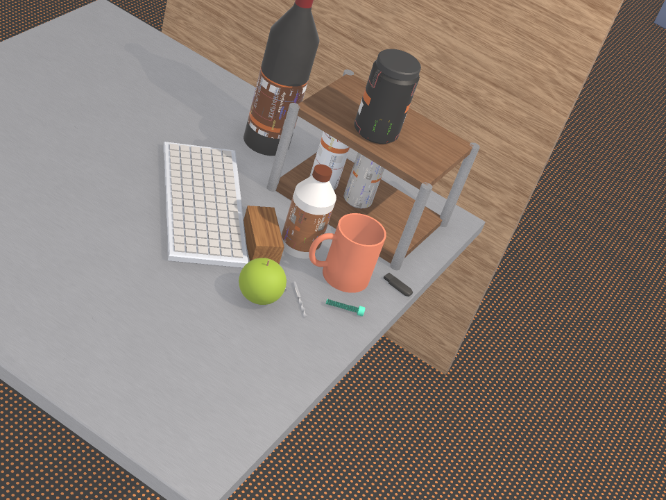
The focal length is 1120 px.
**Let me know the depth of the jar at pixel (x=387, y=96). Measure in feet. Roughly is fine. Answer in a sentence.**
I'd say 6 ft.

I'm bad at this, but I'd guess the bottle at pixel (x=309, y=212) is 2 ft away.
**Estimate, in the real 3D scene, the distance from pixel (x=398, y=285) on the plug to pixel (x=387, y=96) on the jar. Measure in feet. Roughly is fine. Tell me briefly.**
Looks like 1 ft.

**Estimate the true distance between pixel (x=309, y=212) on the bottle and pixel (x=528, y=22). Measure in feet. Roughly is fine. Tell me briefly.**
2 ft

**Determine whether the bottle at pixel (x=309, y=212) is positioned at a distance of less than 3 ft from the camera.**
No

